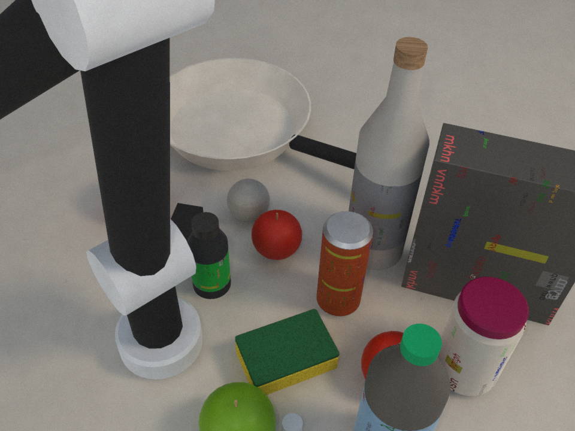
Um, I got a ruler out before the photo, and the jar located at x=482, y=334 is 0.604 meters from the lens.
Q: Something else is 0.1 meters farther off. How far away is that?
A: 0.704 meters
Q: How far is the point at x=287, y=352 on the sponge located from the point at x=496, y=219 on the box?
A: 0.262 meters
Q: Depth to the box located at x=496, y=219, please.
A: 0.658 meters
